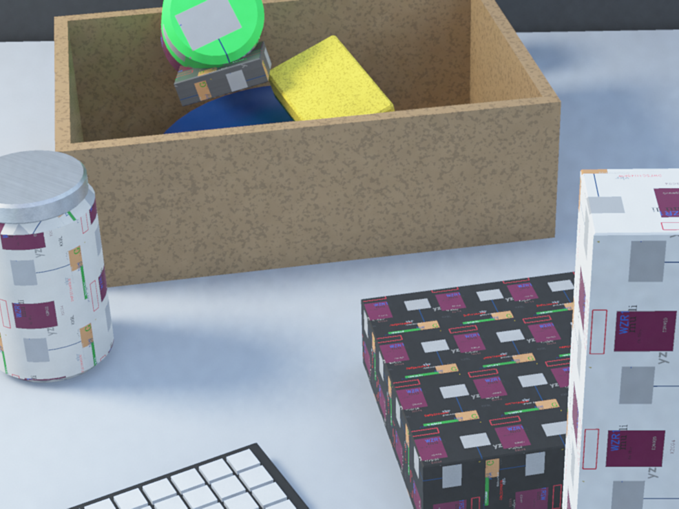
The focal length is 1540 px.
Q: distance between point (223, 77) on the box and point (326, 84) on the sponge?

8.4 cm.

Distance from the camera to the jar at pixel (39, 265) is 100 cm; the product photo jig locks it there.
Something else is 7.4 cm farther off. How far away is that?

107.4 cm.

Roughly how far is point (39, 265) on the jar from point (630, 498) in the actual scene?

45.2 cm.

